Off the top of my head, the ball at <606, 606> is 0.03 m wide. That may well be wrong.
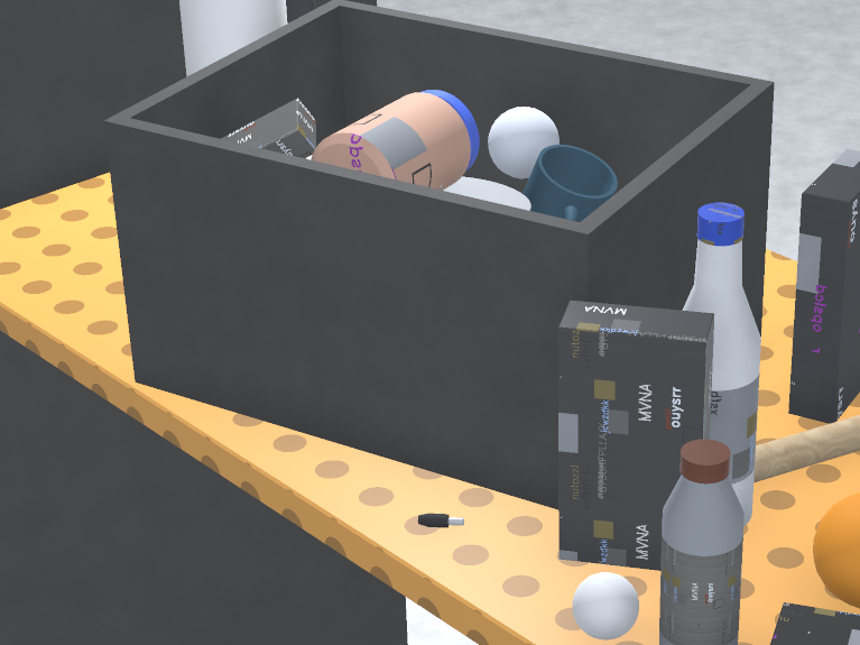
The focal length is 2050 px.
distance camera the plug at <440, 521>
1.42 m.

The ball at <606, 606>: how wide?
0.04 m.

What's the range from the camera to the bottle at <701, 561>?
1.24 m.

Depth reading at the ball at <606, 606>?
1.29 m.

